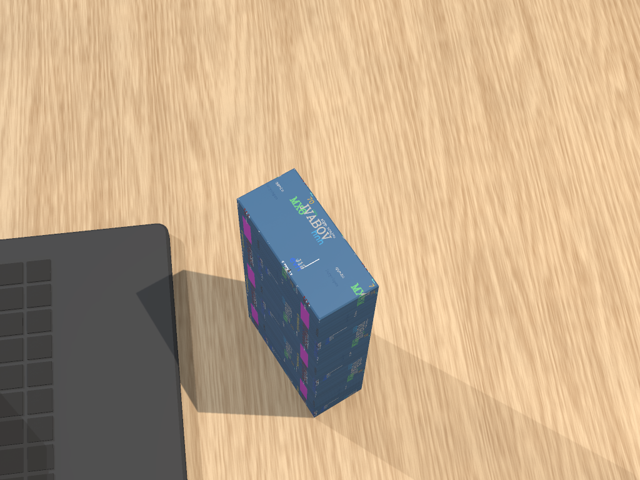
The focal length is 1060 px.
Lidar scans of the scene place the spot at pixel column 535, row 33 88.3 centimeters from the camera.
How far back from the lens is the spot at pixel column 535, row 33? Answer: 88.3 centimeters.
